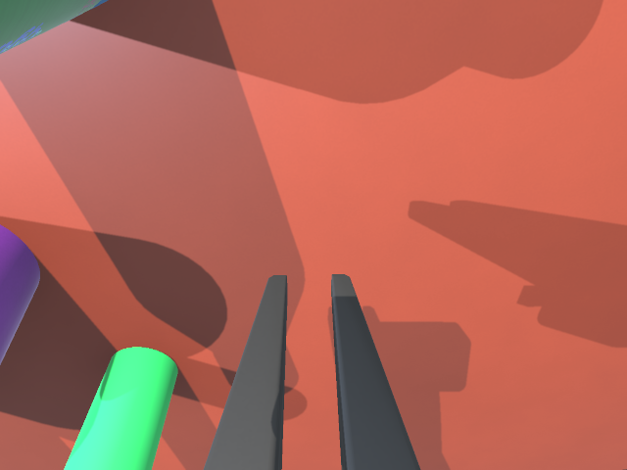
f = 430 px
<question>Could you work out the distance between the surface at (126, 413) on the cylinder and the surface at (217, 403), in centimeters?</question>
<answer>6.2 cm</answer>
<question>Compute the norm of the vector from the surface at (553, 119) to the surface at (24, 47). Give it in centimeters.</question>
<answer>15.6 cm</answer>
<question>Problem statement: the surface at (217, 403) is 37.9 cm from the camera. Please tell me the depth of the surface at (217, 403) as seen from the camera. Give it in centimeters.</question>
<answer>37.9 cm</answer>
